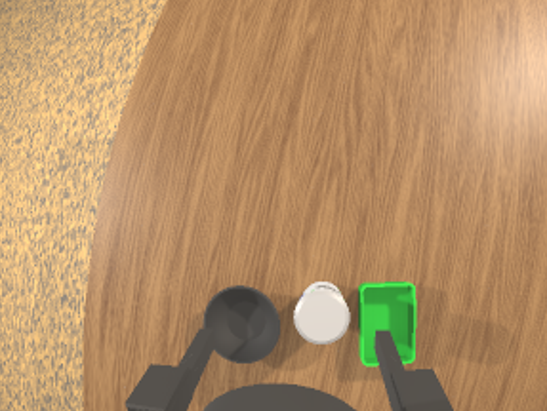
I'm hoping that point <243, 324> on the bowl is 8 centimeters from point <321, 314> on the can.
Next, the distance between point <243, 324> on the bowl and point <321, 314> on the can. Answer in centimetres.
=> approx. 17.1 centimetres
